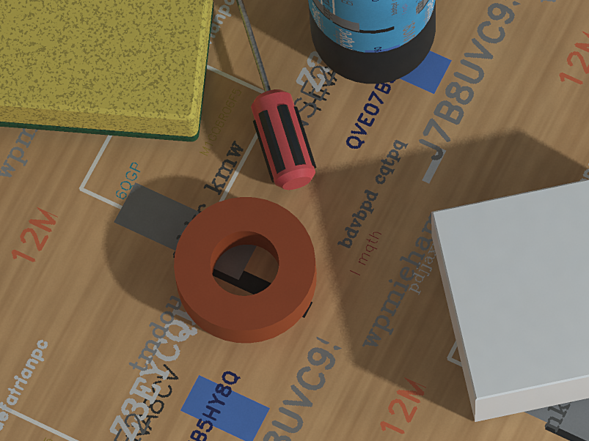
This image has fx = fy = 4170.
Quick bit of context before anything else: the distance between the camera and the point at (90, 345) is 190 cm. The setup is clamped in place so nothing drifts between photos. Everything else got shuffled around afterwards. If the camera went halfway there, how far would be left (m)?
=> That comes to 0.95 m.
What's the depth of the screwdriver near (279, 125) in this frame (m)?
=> Depth: 1.91 m.
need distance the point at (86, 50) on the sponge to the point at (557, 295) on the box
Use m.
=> It comes to 0.25 m.
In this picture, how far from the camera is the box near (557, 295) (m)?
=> 1.86 m.
